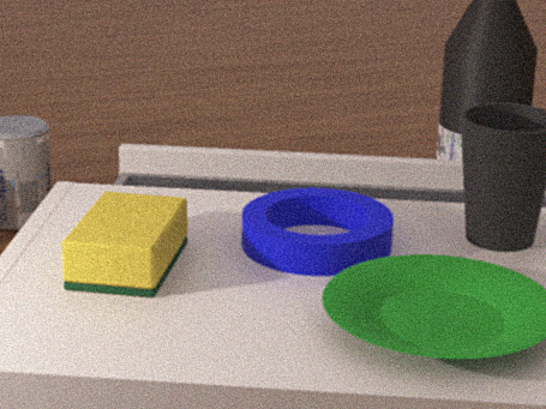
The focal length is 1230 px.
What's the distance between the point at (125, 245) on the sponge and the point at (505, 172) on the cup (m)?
The distance is about 0.272 m.

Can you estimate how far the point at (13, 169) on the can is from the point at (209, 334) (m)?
It comes to 0.586 m.

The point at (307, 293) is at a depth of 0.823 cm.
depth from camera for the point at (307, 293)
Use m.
Roughly 0.823 m. The 0.823 cm figure must have the wrong number or unit.

